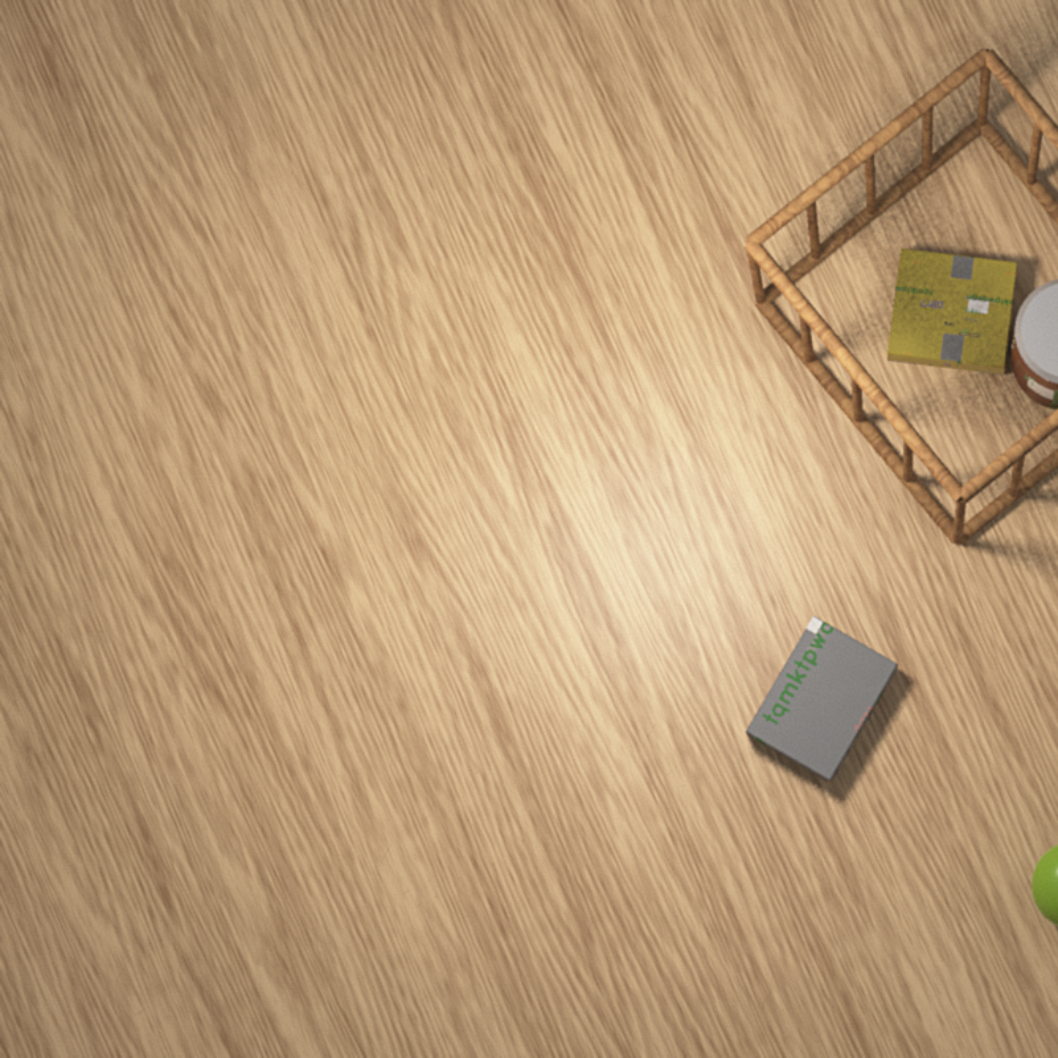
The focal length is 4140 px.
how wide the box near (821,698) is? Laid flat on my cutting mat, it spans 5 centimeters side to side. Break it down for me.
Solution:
True size ≈ 5.0 cm (from the question)
There's nothing to calculate: the width is 5.0 cm.
